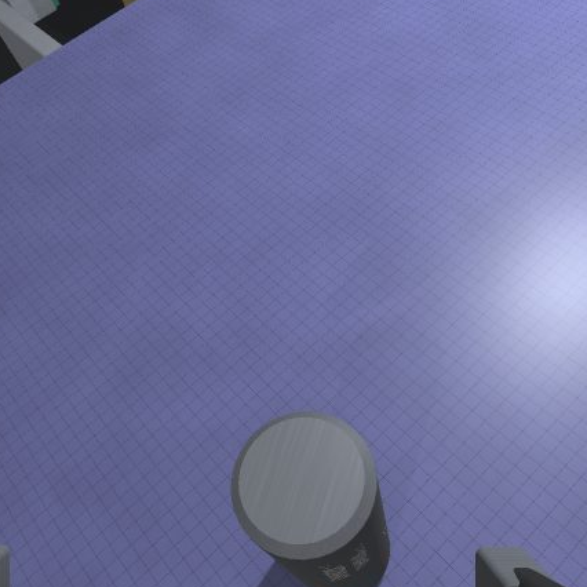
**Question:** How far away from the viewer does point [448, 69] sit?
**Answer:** approx. 516 millimeters

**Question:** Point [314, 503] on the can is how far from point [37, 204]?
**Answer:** approx. 419 millimeters

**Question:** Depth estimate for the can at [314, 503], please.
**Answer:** approx. 196 millimeters

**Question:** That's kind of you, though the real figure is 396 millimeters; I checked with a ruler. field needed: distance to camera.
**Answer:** 396 millimeters

